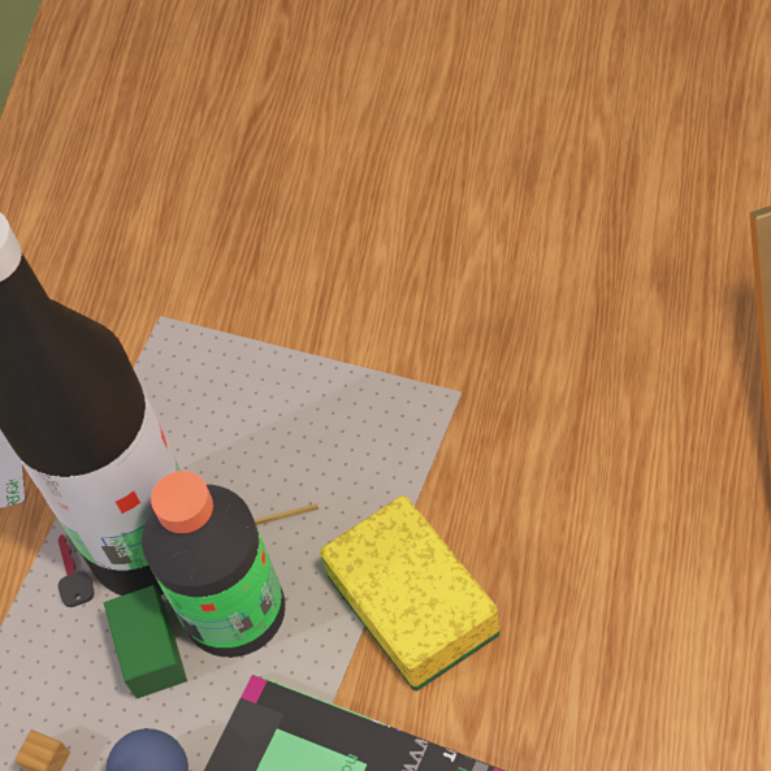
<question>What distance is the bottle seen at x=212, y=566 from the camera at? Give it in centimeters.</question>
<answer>approximately 80.7cm</answer>
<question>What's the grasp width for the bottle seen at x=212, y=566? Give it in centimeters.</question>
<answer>approximately 6cm</answer>
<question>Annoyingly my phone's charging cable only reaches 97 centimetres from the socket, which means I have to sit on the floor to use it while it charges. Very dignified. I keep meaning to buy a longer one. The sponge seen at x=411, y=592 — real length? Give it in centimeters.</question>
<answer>approximately 9.8cm</answer>
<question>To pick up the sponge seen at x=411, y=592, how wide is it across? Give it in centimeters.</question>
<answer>approximately 6.5cm</answer>
